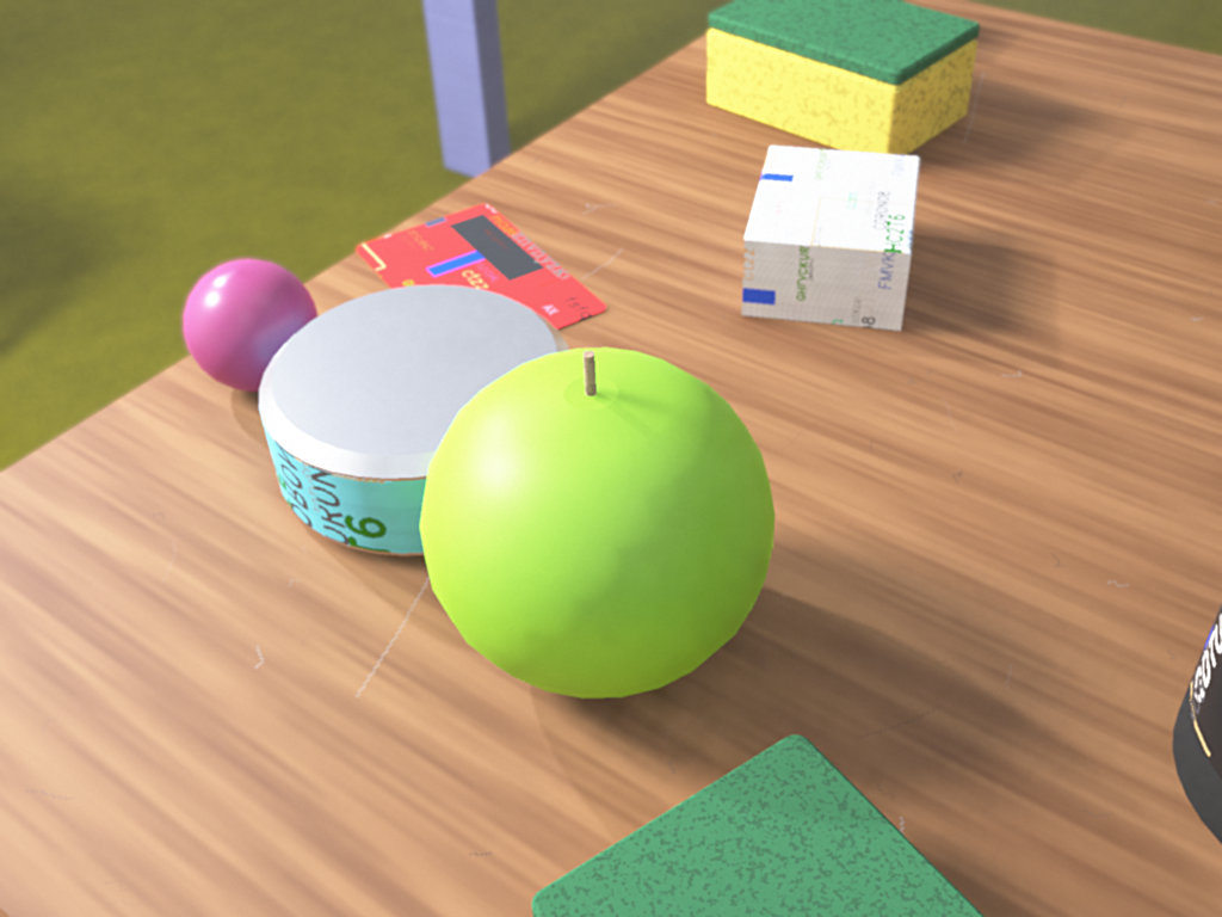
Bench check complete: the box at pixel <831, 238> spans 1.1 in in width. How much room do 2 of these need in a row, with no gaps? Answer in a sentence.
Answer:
Going by the figure you gave, it's 2.2 in.
